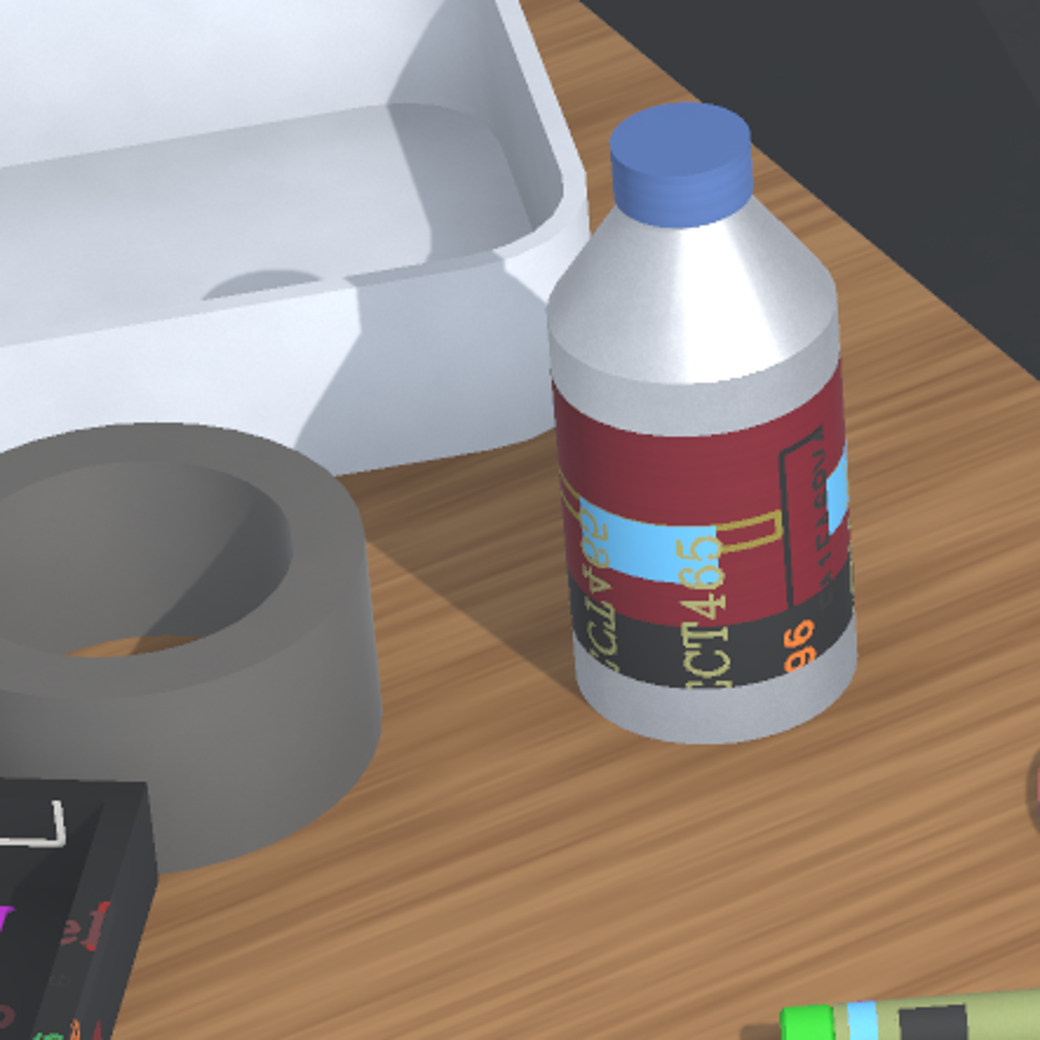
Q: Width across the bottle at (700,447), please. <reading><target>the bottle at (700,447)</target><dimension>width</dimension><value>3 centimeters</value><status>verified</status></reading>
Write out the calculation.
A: Actual size = 3.0 cm (from the question)
So the width is 3.0 cm.
